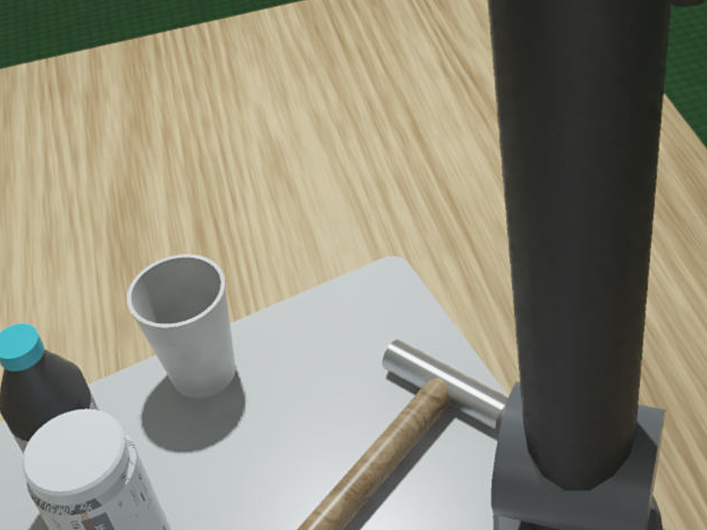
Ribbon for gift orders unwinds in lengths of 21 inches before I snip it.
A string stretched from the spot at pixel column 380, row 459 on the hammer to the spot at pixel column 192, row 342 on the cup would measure 6.6 inches.
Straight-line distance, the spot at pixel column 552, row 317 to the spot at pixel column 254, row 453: 15.9 inches.
